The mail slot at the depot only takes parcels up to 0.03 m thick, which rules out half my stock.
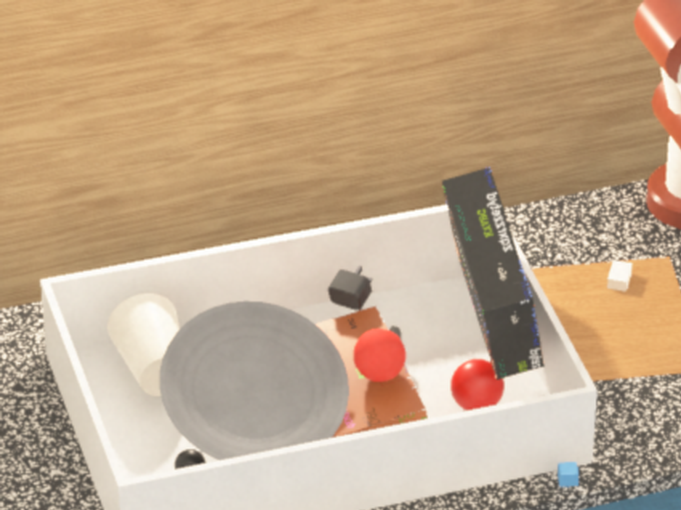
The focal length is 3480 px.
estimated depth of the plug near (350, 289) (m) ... 4.39
